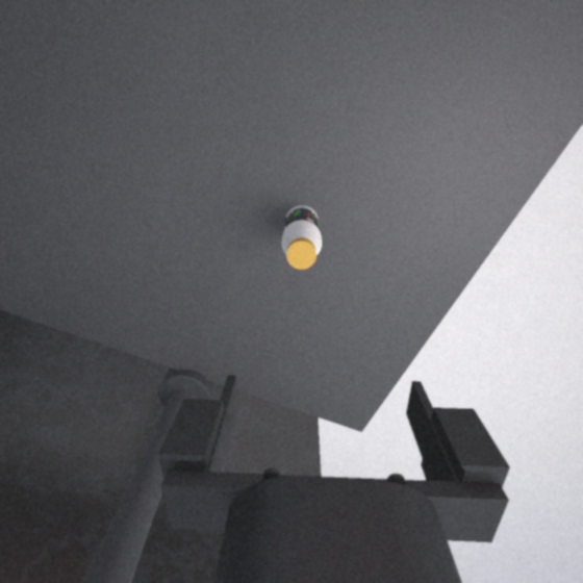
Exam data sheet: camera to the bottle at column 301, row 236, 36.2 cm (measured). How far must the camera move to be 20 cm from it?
16.2 cm.
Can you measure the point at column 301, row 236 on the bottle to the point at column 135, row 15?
30.5 cm.
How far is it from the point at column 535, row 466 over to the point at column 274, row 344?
210.7 cm.
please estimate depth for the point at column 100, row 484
57.4 cm.
